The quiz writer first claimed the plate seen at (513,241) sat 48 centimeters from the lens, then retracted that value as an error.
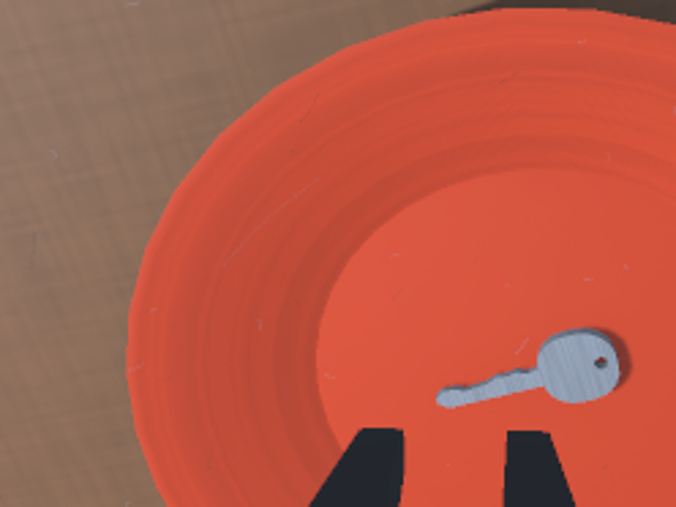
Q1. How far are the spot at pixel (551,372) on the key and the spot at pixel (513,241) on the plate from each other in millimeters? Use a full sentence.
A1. Going straight from the spot at pixel (551,372) on the key to the spot at pixel (513,241) on the plate covers 42 millimetres.

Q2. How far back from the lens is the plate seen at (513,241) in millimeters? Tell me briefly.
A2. The plate seen at (513,241) sits 310 millimetres from the camera.

